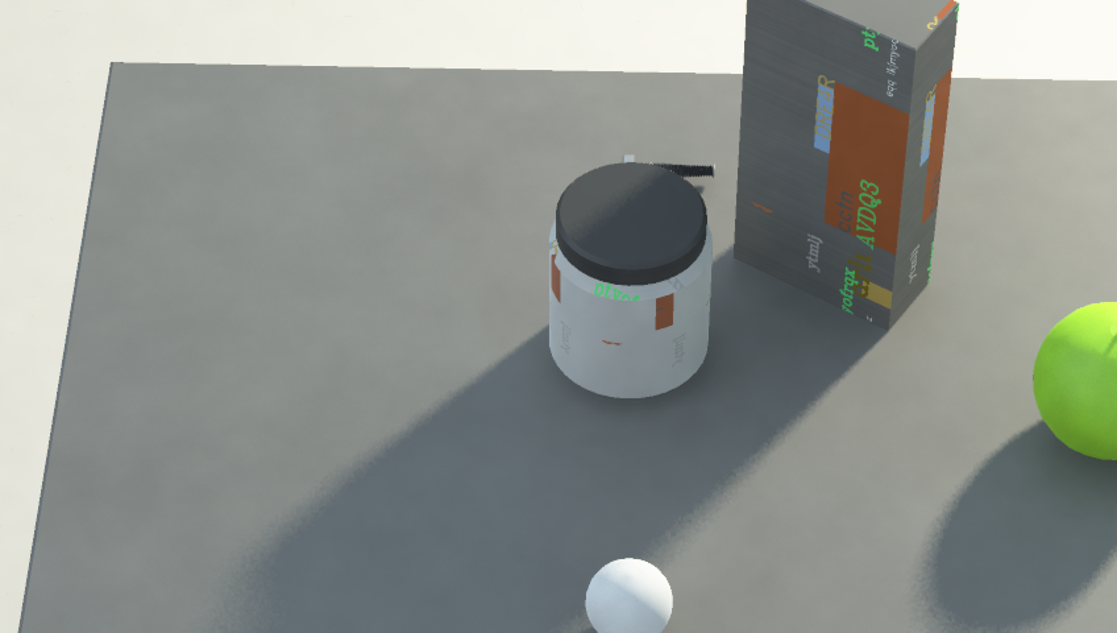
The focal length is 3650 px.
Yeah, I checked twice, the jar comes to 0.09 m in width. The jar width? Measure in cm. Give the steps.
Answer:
True size: about 9.0 cm (your figure)
No estimate is needed, so the answer is 9.0 cm.
